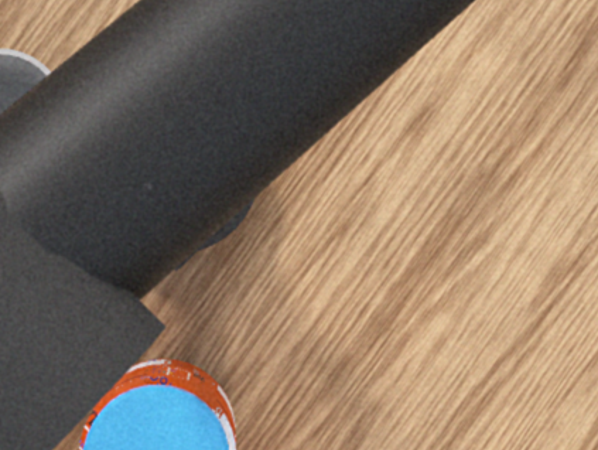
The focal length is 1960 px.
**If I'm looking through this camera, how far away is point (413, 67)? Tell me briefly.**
Point (413, 67) has a depth from the camera of 1.143 m.

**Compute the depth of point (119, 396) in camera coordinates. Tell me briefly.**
Measured from the camera, point (119, 396) is 1.012 m away.

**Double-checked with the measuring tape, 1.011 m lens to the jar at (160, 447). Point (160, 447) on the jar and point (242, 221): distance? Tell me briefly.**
The direct distance between point (160, 447) on the jar and point (242, 221) works out to 0.178 m.

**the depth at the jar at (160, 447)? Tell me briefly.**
The jar at (160, 447) is at a depth of 1.011 m.

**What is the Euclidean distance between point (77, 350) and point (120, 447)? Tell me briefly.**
The Euclidean distance from point (77, 350) to point (120, 447) measures 0.591 m.

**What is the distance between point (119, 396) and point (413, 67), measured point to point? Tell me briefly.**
The Euclidean distance from point (119, 396) to point (413, 67) measures 0.273 m.

